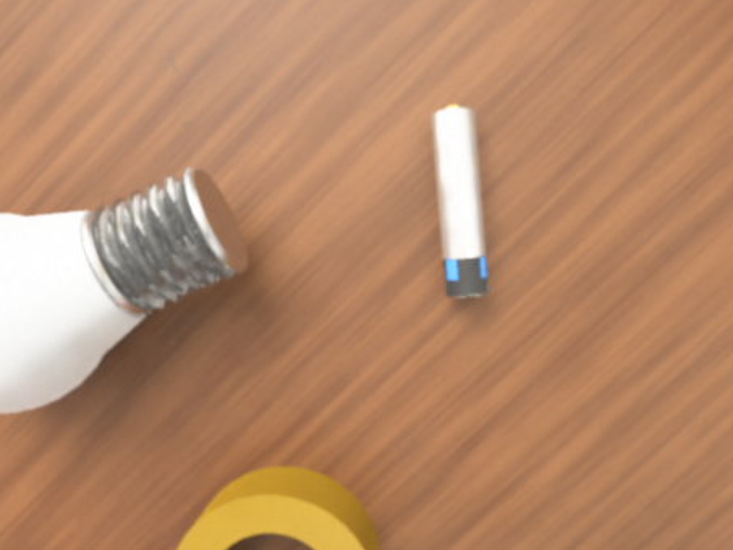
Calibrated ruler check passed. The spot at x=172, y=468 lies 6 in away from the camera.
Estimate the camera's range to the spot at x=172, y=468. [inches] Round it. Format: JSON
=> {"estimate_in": 6}
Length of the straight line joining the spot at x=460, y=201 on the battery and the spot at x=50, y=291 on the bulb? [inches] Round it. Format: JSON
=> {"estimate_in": 3}
